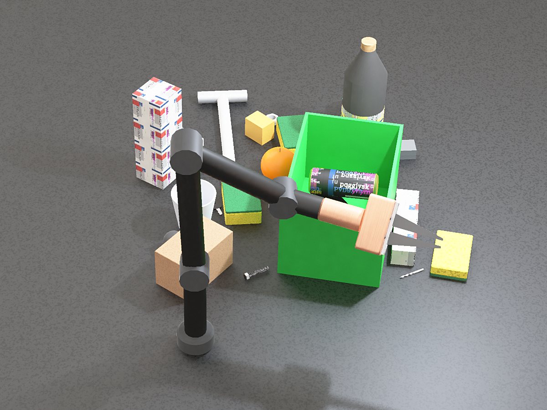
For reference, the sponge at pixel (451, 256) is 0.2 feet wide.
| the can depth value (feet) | 7.6 |
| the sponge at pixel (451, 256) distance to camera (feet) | 7.6 |
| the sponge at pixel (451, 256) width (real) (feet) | 0.2 |
